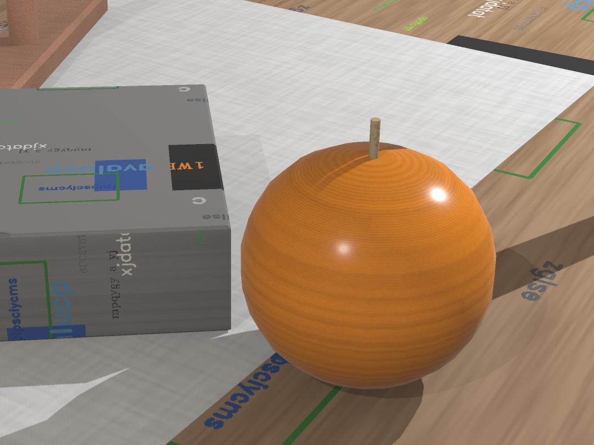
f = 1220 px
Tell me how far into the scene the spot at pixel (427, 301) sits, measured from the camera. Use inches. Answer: 11.5
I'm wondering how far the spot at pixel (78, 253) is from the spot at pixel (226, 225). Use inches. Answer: 1.6
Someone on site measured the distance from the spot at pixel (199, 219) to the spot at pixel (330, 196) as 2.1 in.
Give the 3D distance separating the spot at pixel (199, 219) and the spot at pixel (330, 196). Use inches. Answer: 2.1
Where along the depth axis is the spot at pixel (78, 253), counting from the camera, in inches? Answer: 13.1
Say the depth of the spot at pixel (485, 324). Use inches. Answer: 14.1
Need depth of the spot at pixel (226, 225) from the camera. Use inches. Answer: 13.3
